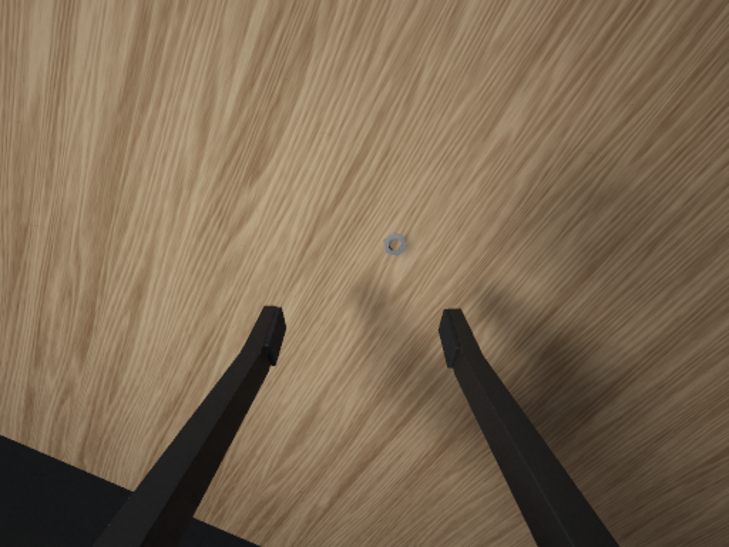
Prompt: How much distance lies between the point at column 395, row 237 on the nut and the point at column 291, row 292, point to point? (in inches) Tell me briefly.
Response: Just about 3.3 in.

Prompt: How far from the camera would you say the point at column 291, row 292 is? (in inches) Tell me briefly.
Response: Close to 7.9 in.

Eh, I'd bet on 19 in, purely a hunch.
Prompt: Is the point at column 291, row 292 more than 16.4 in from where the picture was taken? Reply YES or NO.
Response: NO

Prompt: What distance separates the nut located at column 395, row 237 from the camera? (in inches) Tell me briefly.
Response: Somewhere near 6.9 in.

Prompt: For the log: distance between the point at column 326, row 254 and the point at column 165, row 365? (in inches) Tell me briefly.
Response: About 6.7 in, straight-line.

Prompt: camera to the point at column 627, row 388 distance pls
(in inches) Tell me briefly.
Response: 8.1 in, roughly.

